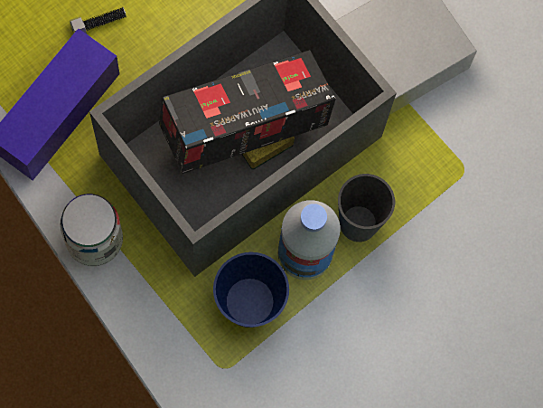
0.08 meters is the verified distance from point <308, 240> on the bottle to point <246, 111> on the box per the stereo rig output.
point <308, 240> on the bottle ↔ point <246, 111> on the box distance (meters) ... 0.08
